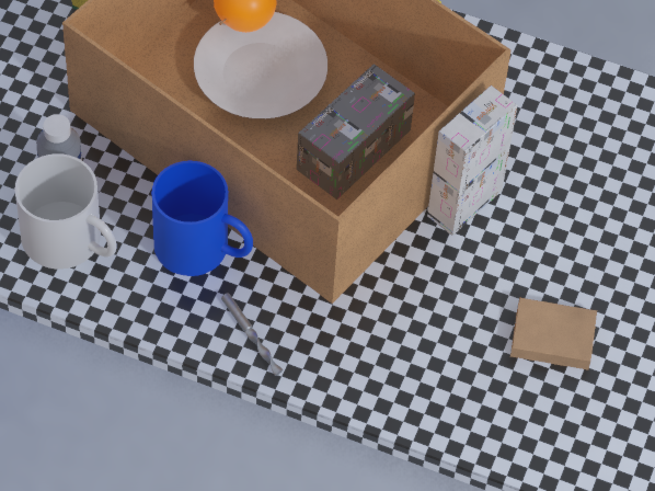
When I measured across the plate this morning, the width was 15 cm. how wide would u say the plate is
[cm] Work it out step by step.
Physical size ≈ 15.0 cm, as given
There's nothing to calculate: the width is 15.0 cm.
